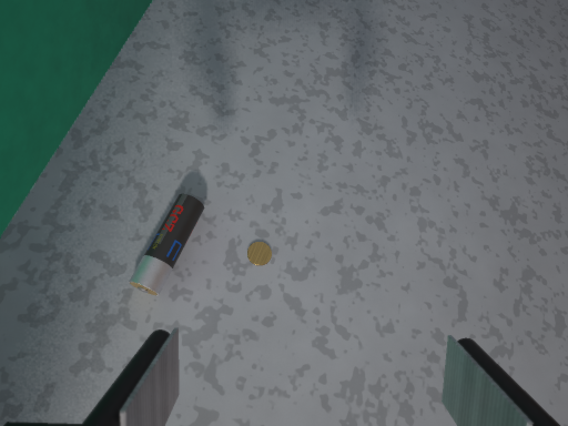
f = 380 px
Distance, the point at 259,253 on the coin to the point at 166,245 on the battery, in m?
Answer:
0.067 meters
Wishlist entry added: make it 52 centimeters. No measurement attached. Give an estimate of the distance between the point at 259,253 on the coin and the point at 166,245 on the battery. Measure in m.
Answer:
Roughly 0.067 meters.
